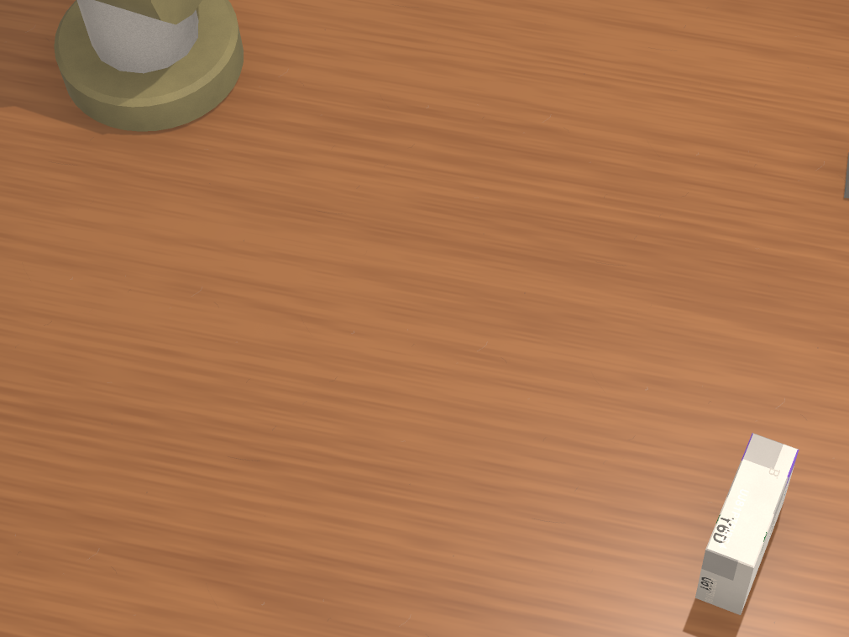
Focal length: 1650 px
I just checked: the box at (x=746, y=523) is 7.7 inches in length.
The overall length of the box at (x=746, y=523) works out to 7.7 inches.
